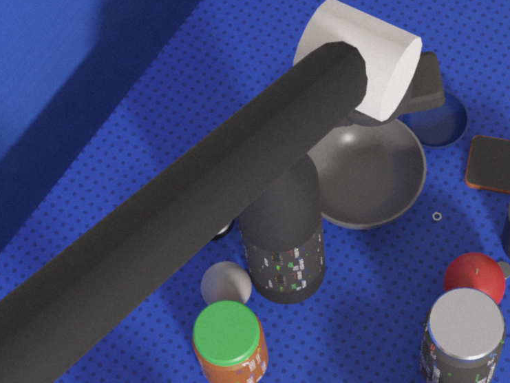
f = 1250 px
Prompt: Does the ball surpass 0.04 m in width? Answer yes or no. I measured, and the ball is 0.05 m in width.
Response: Yes.

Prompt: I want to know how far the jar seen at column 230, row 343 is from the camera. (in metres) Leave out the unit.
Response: 1.18

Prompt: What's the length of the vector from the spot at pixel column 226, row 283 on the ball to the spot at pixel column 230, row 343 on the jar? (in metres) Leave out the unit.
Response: 0.09

